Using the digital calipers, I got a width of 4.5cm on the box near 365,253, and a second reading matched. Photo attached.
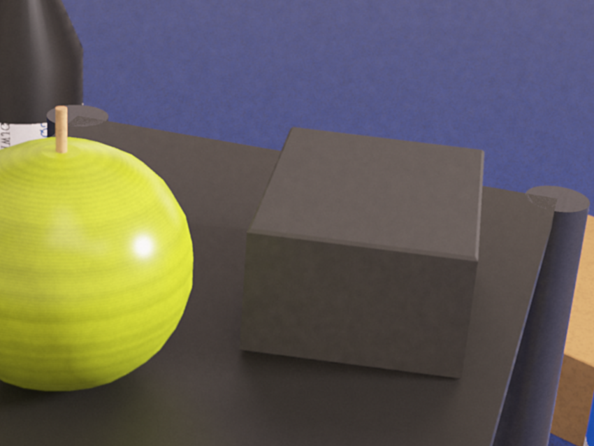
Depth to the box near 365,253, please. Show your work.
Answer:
Physical size = 4.5 cm (as stated)
Edges: (247, 236), (476, 265)
Size in pixels = √((476 − 247)² + (265 − 236)²) = 231 px
Focal length ≈ 1410 px
Distance from the camera = focal length × physical size / size in pixels = 1410 × 4.5 / 231 = 27.5 cm
